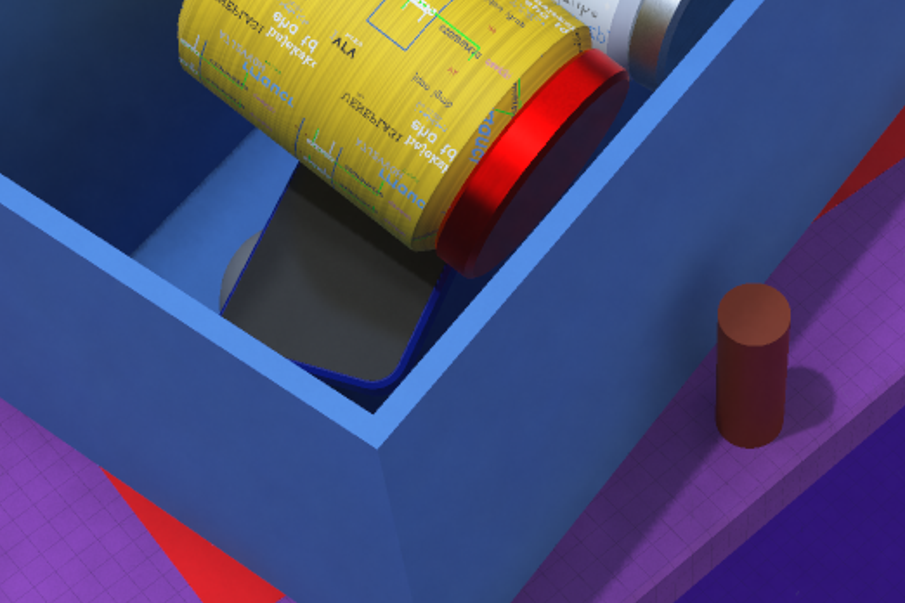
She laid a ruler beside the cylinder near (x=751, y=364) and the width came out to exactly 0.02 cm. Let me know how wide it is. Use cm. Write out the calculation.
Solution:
0.02 cm can't be right, so I'll go by the picture.
Depth ≈ 76.0 cm
Edge pixels: (717, 364), (786, 367)
Span in pixels = √((786 - 717)² + (367 - 364)²) = 69 px
Focal length ≈ 2350 px
Real span = depth · span in pixels / focal length = 76.0 · 69 / 2350 = 2.2 cm
